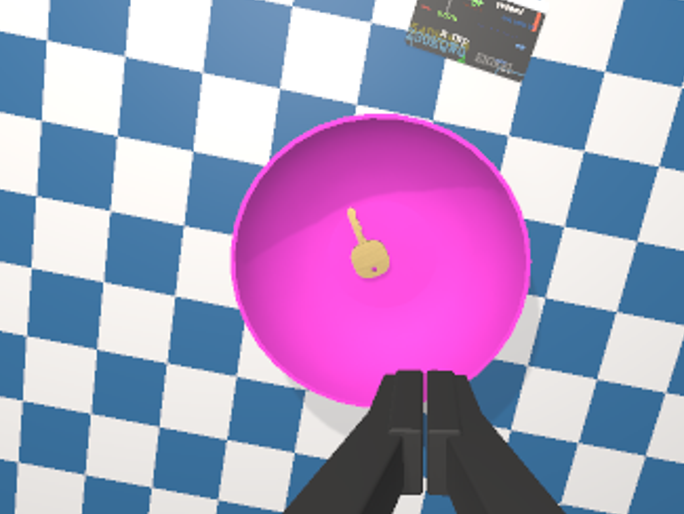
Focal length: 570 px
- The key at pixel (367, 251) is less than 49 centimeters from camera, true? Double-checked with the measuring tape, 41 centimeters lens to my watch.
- yes
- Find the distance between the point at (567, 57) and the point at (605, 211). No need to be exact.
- The distance is about 11 centimeters.
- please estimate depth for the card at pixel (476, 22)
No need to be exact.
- It's about 39 centimeters away.
